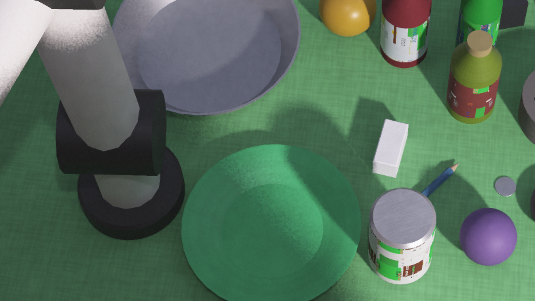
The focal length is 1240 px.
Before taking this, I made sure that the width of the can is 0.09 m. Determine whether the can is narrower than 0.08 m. Nope.
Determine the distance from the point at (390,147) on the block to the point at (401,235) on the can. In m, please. 0.21 m.
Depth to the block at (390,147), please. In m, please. 1.91 m.
